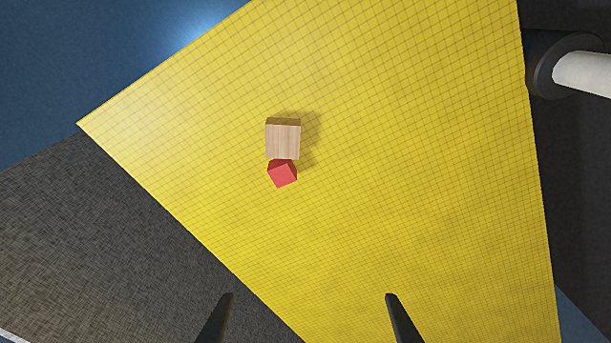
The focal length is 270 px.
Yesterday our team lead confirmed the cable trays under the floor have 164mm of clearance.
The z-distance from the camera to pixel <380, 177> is 476mm.
